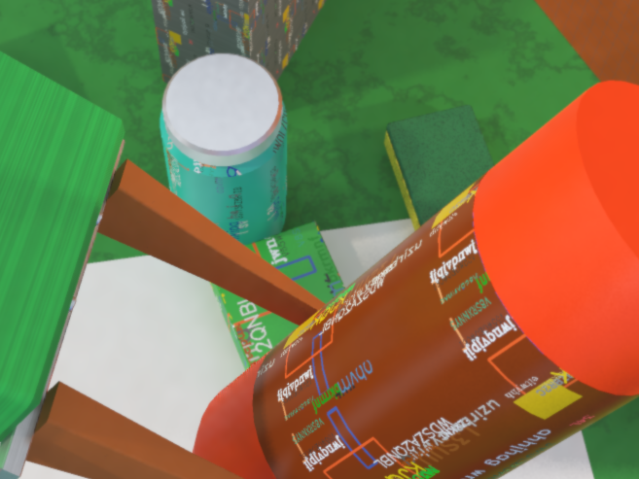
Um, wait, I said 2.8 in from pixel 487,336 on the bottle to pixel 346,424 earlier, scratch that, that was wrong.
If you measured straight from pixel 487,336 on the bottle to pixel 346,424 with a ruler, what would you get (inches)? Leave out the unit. 2.4
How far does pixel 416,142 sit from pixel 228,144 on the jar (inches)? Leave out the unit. 6.6
